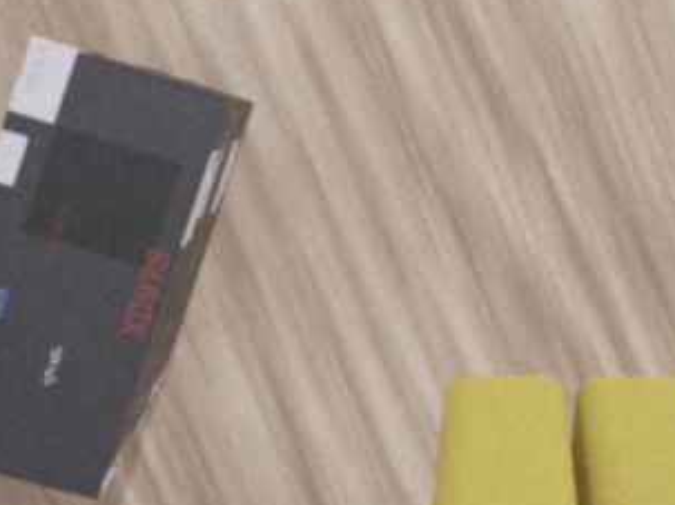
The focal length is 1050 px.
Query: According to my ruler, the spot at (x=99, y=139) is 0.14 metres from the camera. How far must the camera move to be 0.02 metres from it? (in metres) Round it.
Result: 0.12
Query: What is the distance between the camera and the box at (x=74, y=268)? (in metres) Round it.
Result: 0.14
